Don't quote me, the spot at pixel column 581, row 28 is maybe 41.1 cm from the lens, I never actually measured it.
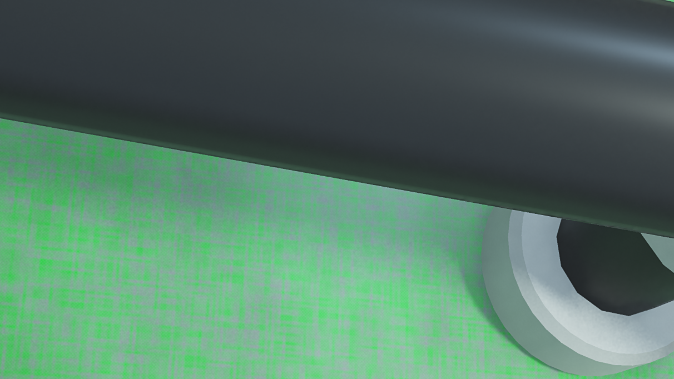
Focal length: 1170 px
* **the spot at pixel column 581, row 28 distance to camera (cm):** 25.2
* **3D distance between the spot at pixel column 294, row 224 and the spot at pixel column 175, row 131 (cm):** 22.9
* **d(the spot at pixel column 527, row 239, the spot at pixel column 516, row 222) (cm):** 0.9
